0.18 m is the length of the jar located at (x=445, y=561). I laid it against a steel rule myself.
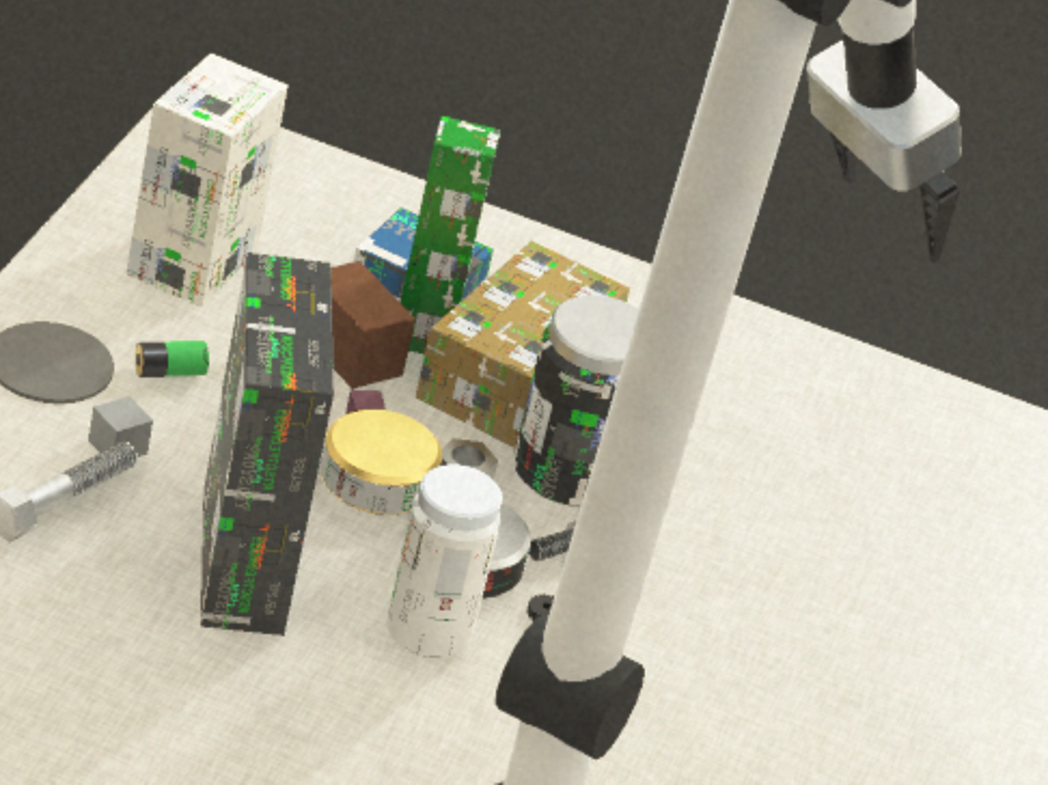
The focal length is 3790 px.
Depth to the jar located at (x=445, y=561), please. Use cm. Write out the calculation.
Real size ≈ 18.0 cm (given)
Edges: (423, 653), (466, 466)
Size in pixels = √((466 - 423)² + (653 - 466)²) = 192 px
Distance = focal length × real size / size in pixels = 3790 × 18.0 / 192 = 355.3 cm
